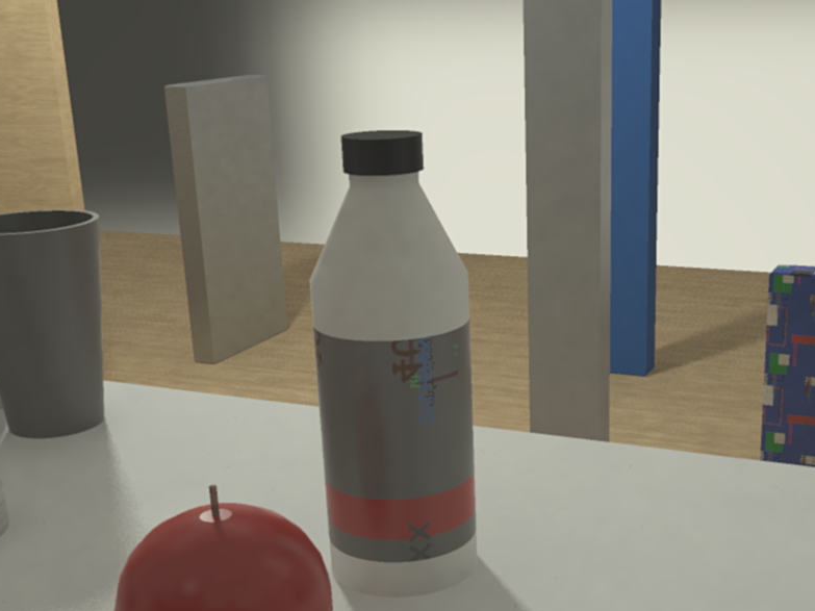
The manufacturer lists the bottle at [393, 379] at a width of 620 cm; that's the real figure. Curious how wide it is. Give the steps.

620 cm can't be right, so I'll go by the picture.
Depth ≈ 45.8 cm
Endpoints: (316, 366), (470, 360)
Size in the image = √((470 - 316)² + (366 - 360)²) = 154 px
Focal length ≈ 1210 px
Physical size = depth · size in the image / focal length = 45.8 · 154 / 1210 = 5.8 cm
